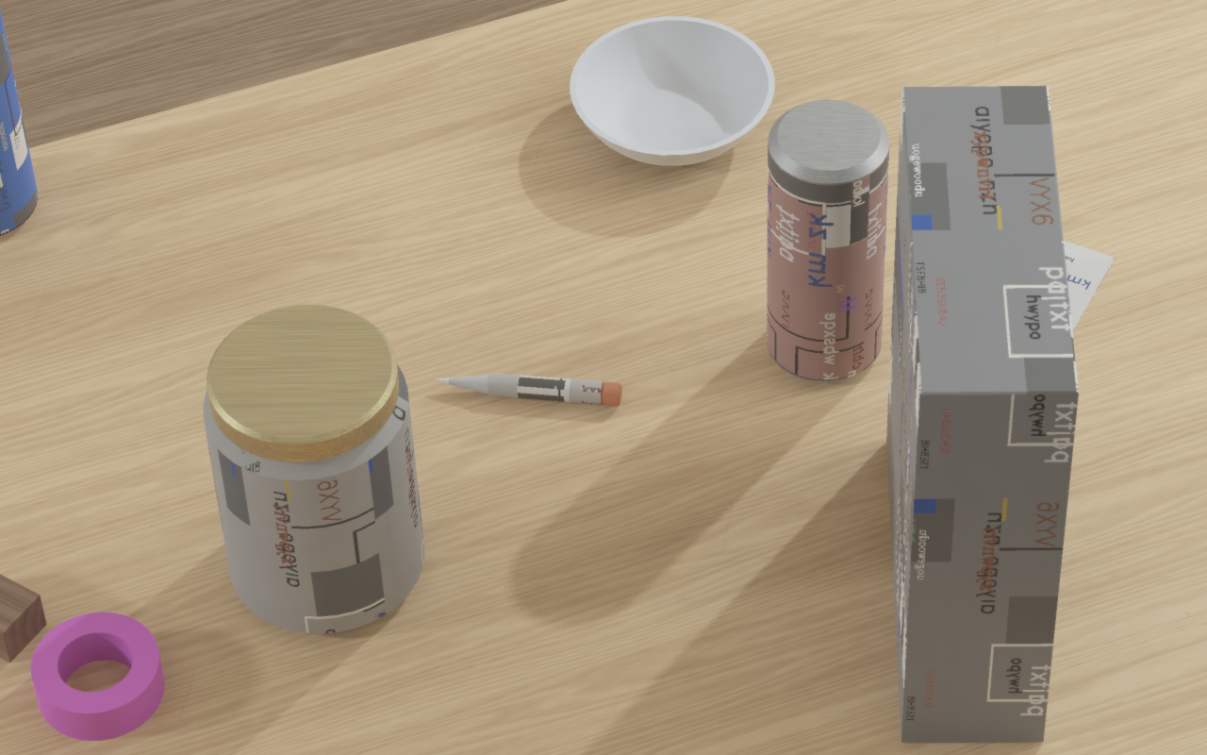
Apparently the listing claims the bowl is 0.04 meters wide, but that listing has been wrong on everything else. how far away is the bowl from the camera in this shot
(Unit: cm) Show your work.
True size ≈ 9.9 cm
Opposite edges: (570, 91), (773, 91)
Size in the image = 773 − 570 = 203 px
Focal length ≈ 3530 px
Depth = focal length × true size ÷ size in the image = 3530 × 9.9 ÷ 203 = 172.2 cm
